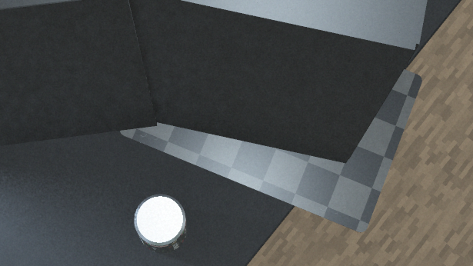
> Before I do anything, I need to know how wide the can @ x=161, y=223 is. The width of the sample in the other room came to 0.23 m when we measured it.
I'd put it at 0.07 m.
